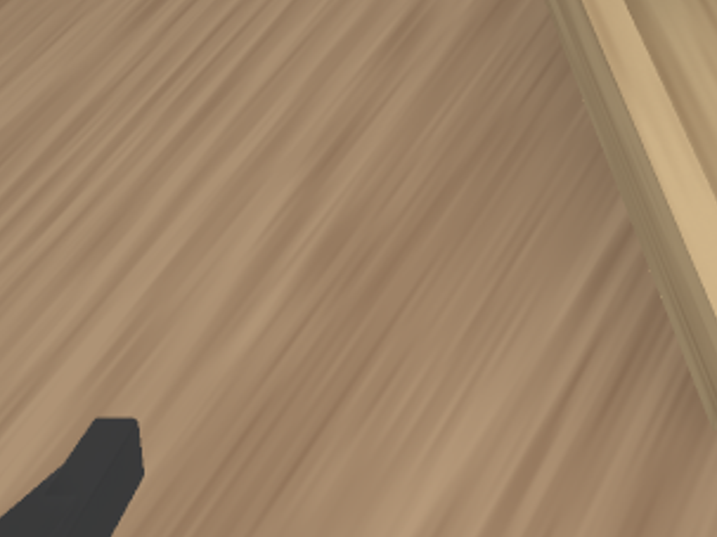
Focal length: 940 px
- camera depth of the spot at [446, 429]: 15.1 centimetres
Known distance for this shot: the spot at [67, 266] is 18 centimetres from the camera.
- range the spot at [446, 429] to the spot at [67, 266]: 7.7 centimetres
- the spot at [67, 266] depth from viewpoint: 18 centimetres
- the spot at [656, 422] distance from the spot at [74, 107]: 13.1 centimetres
